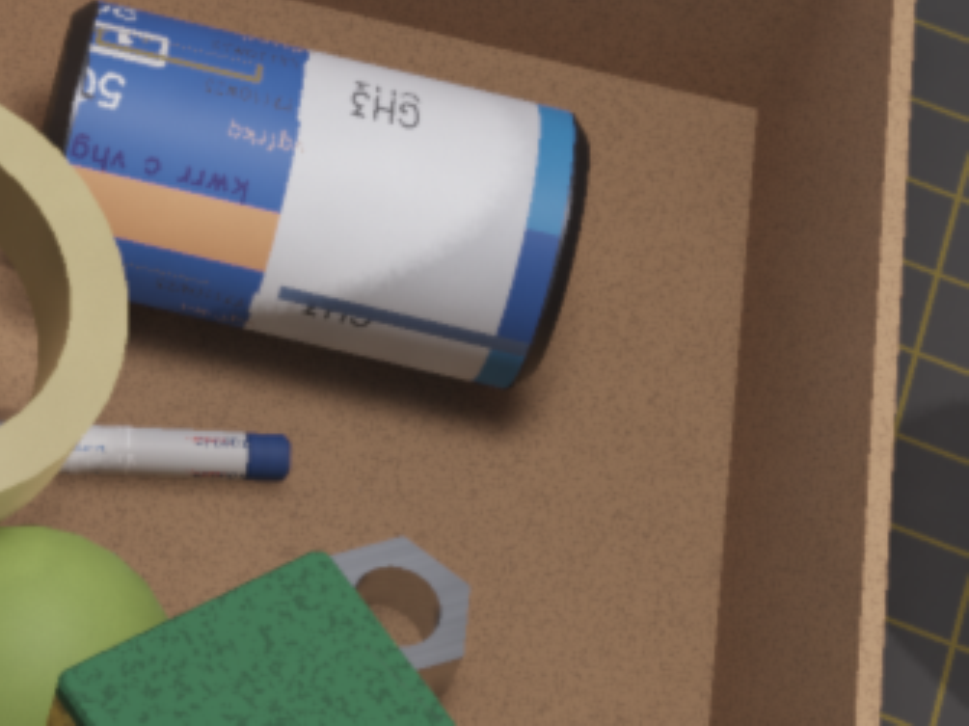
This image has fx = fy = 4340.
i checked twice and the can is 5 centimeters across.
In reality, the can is 5 centimeters wide.
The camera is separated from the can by 75 centimeters.
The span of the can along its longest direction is 9 centimeters.
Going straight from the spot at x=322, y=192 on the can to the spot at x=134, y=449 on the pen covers 6 centimeters.
